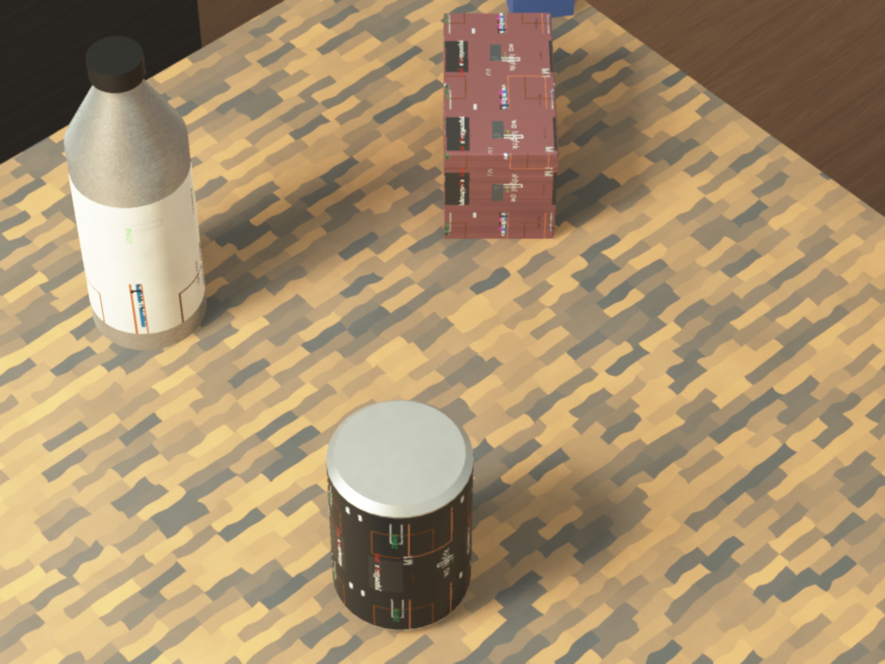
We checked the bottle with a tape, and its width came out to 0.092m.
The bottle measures 0.092m across.
